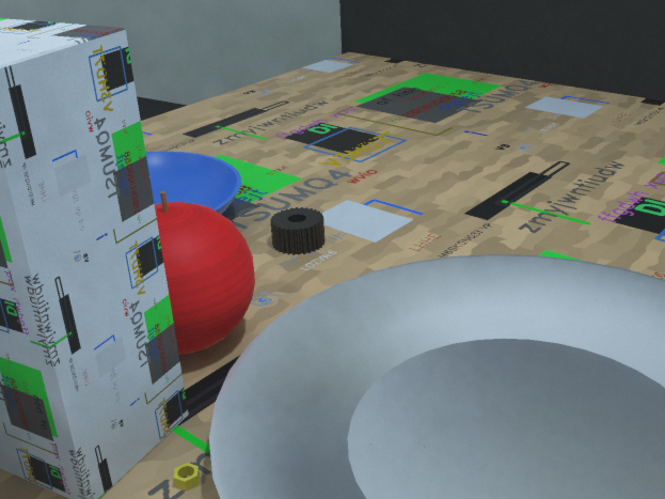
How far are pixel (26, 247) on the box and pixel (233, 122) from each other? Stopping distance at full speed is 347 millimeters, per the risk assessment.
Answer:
501 millimeters.
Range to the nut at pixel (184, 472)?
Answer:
333 millimeters.
